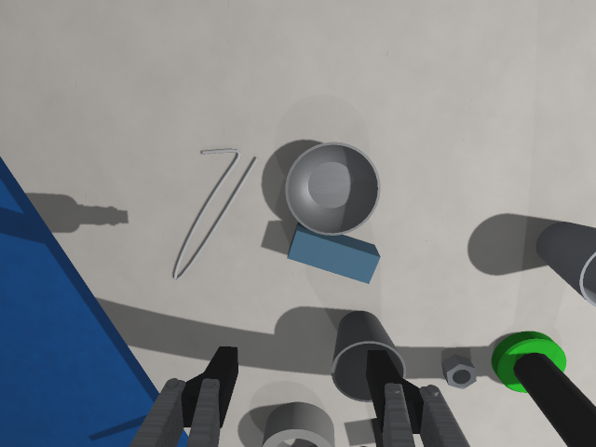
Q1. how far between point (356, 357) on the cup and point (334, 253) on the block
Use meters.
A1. 0.168 meters

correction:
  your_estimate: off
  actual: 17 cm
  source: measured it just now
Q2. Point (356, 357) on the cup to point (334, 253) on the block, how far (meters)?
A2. 0.17 meters

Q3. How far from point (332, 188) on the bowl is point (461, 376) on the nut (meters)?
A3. 0.337 meters

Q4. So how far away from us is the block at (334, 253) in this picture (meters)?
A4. 0.402 meters

